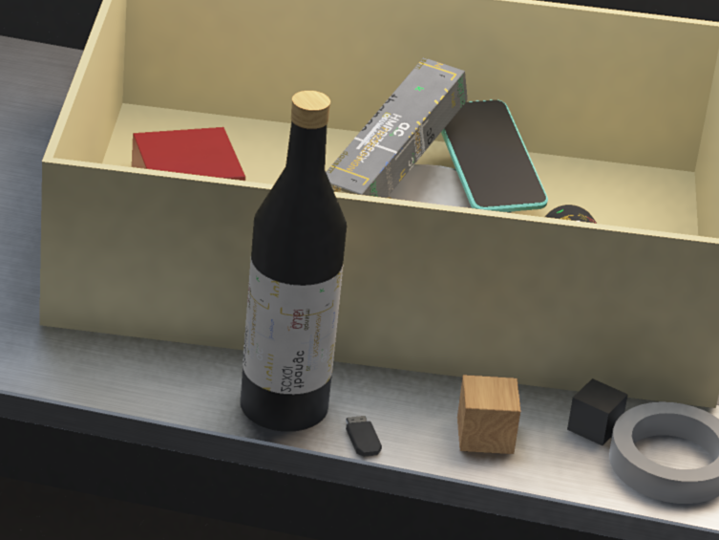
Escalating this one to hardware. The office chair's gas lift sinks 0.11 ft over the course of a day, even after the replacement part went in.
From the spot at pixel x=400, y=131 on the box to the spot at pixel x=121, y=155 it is 1 ft.
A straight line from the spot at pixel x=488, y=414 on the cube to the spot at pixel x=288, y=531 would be 3.8 ft long.
